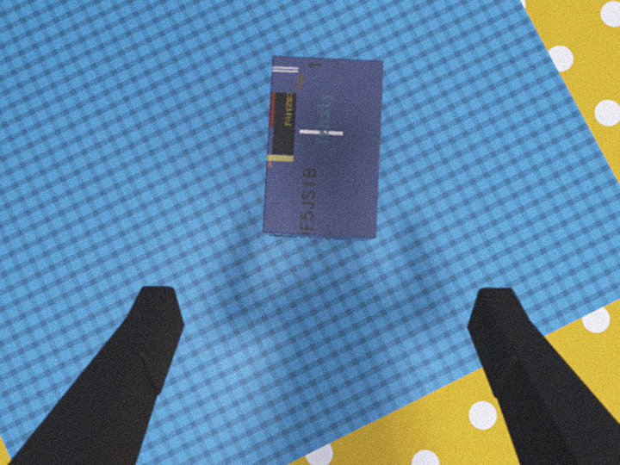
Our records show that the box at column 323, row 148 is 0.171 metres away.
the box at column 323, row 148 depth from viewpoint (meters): 0.171
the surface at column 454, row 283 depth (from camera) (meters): 0.205
